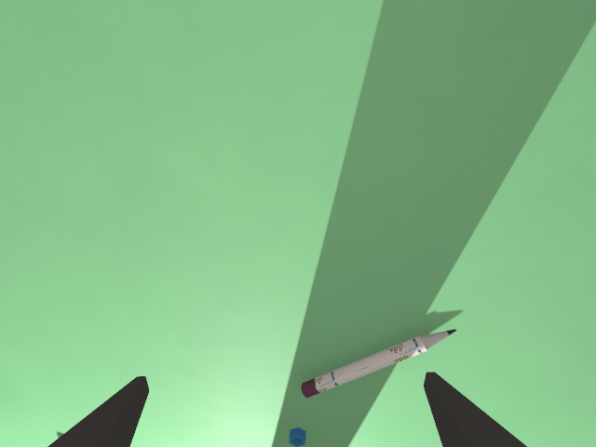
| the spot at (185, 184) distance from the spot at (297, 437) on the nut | 27 cm. |
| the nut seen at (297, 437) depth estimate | 33.1 cm. |
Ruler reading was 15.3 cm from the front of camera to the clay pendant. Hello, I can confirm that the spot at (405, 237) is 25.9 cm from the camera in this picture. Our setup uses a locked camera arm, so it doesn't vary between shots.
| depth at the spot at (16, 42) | 21.2 cm. |
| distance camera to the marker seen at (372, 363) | 29.9 cm. |
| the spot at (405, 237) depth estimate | 25.9 cm. |
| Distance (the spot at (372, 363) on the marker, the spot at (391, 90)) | 22.8 cm. |
